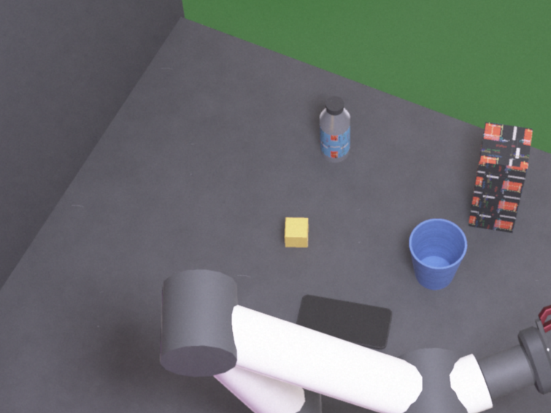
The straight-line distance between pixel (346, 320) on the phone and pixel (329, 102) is 0.36 metres.
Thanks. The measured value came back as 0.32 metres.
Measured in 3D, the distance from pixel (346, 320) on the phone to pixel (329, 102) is 0.32 metres.
